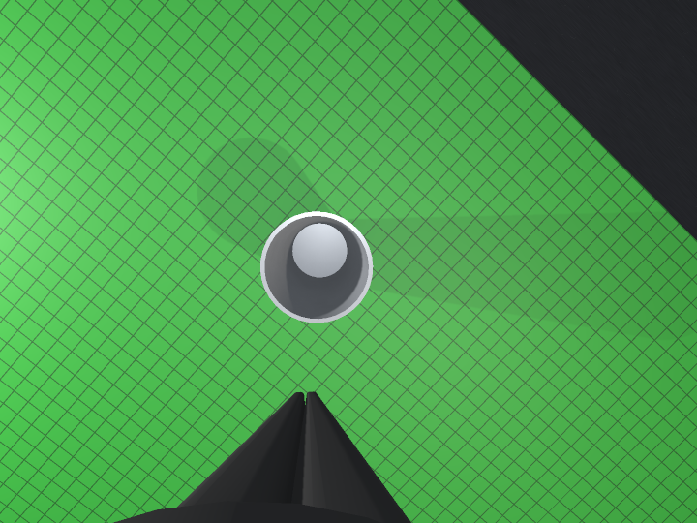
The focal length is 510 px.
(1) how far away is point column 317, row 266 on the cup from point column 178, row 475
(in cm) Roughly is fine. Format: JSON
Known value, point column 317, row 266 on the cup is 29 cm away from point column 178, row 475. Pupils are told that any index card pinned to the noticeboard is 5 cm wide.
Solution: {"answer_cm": 29}
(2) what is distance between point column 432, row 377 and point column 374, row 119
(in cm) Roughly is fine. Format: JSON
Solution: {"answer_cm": 29}
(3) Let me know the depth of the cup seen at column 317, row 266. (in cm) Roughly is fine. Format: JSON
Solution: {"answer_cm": 55}
